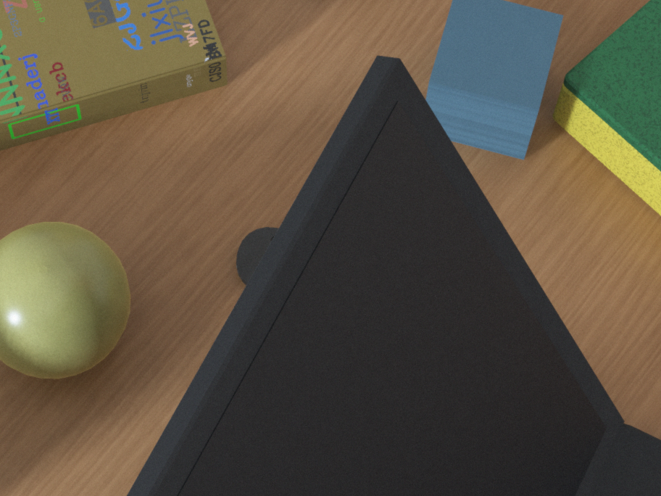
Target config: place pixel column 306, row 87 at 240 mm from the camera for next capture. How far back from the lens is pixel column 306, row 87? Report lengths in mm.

732 mm.

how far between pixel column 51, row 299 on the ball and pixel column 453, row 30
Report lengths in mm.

186 mm.

